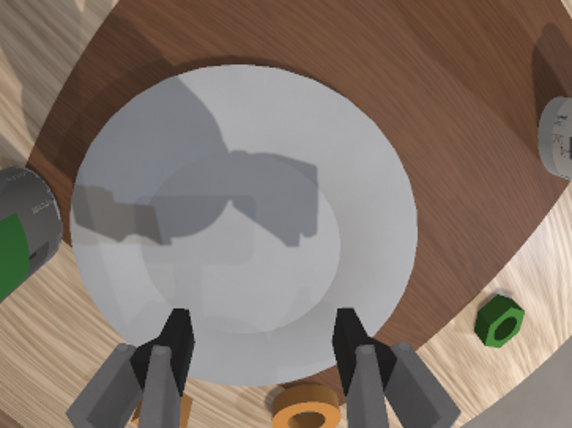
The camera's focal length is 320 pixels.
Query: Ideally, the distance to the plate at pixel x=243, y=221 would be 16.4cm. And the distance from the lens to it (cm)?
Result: 18cm
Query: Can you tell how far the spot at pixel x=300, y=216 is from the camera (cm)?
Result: 18.2cm
